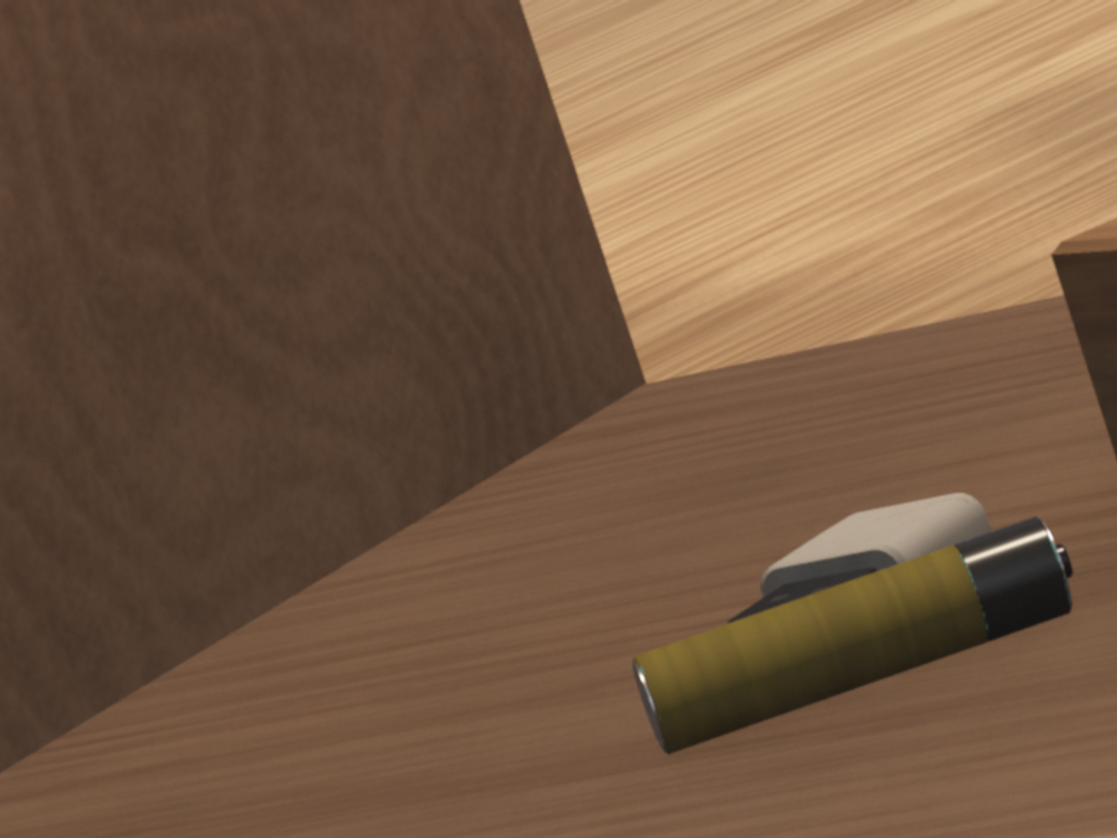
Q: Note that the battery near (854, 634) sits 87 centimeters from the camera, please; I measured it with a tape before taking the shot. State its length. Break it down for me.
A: Distance = 87.0 cm (from the question)
Opposite edges: (644, 707), (1069, 559)
Span in pixels = √((1069 - 644)² + (707 - 559)²) = 450 px
Focal length ≈ 8660 px
Real span = distance · span in pixels / focal length = 87.0 · 450 / 8660 = 4.5 cm
